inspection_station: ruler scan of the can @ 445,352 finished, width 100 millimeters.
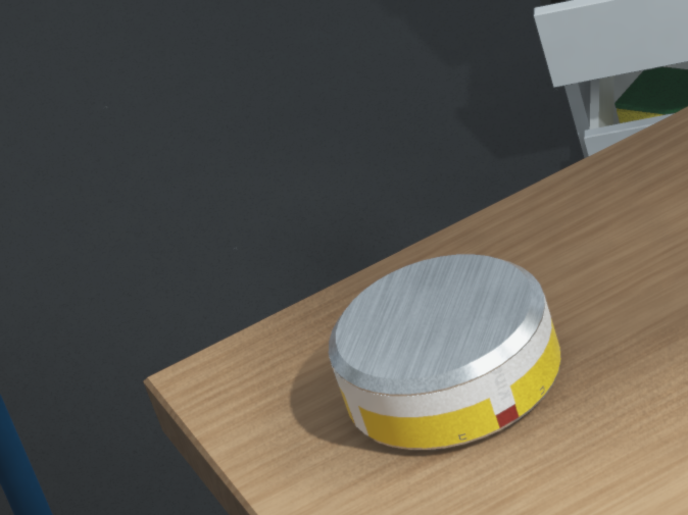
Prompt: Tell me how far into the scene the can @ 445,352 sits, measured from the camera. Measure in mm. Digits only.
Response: 1418

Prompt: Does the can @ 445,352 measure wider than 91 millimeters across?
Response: Yep

